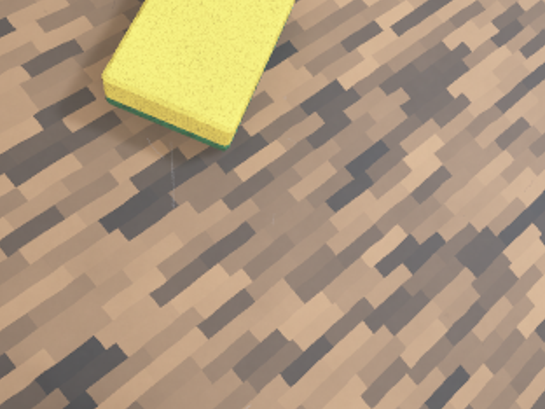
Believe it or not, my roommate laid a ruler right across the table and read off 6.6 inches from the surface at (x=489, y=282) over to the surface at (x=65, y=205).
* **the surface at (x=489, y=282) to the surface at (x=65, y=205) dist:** 6.6 inches
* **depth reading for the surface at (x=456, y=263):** 10 inches
